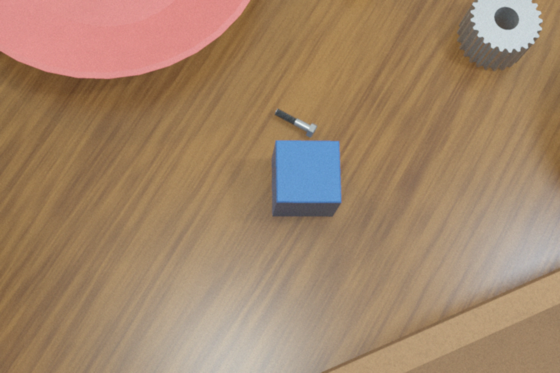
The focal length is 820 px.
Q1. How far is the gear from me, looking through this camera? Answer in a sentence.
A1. It's roughly 0.388 metres from the lens.

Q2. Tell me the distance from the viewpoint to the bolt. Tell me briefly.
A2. Approximately 0.389 metres.

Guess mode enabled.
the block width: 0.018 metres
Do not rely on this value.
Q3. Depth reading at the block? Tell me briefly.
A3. Estimated at 0.358 metres.

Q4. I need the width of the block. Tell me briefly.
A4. roughly 0.03 metres

